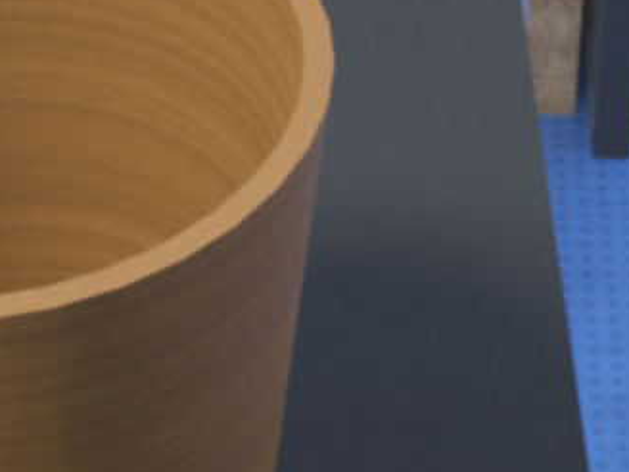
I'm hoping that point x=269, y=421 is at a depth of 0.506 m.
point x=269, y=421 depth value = 0.294 m
